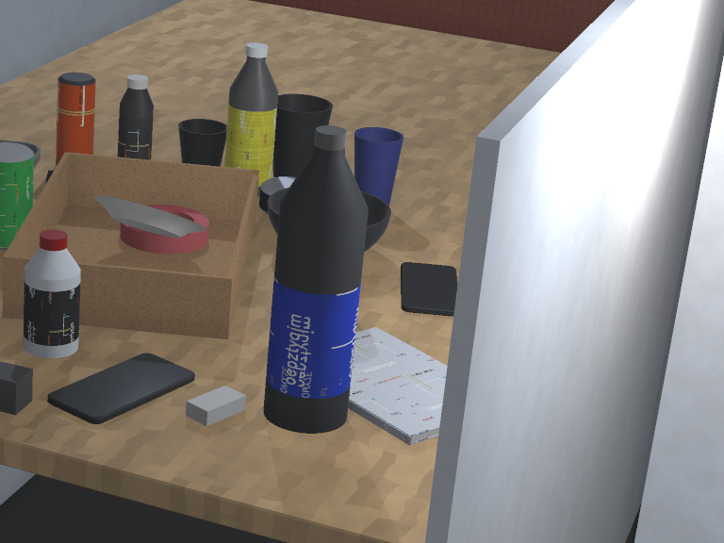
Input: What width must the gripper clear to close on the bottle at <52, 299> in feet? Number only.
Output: 0.2
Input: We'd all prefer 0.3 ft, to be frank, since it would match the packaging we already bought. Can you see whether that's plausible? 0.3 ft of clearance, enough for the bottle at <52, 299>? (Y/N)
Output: Y
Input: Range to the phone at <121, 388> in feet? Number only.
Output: 5.9
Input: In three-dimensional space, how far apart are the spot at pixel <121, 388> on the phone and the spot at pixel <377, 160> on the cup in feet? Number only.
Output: 2.2
